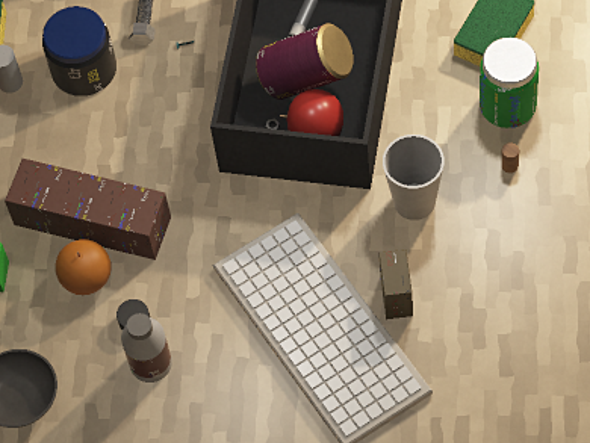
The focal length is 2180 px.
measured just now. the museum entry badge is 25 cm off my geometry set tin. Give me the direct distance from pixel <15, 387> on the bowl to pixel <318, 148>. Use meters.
About 0.48 m.
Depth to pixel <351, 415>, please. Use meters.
About 2.67 m.
